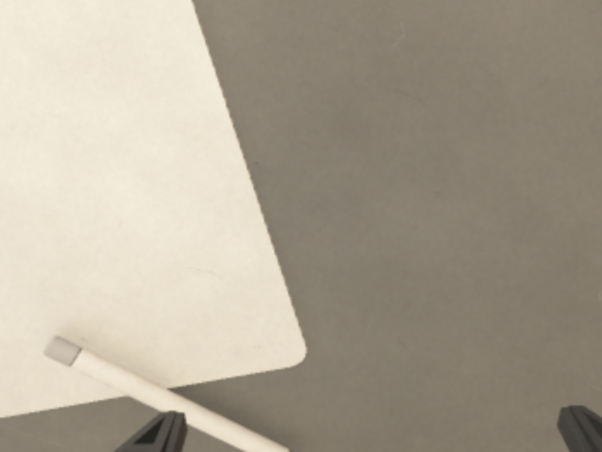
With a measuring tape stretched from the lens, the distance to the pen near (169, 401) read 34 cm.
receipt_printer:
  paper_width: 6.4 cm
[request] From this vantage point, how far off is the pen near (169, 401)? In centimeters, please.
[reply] 34 cm.
